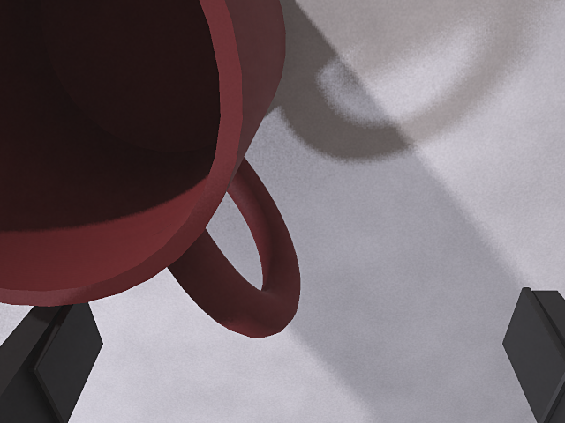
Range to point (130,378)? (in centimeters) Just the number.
19.4
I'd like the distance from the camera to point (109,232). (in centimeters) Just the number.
9.7
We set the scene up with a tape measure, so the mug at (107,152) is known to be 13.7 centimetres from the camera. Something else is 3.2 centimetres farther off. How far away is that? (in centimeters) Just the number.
16.9
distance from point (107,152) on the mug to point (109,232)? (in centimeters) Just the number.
4.8
